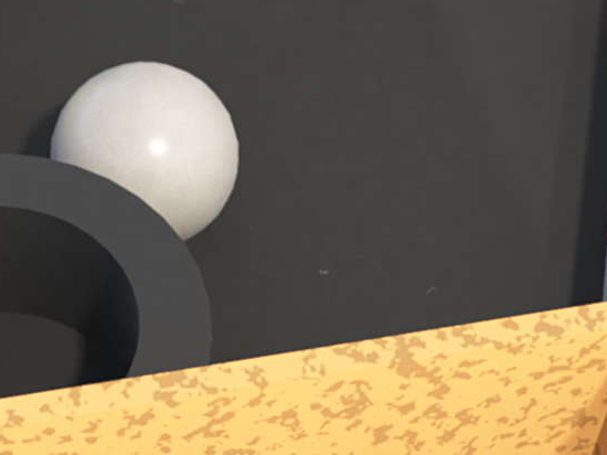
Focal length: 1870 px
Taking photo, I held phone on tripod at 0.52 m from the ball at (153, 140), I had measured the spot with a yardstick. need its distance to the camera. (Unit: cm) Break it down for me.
Distance from the camera ≈ 52.0 cm (as stated)
So the depth is 52.0 cm.
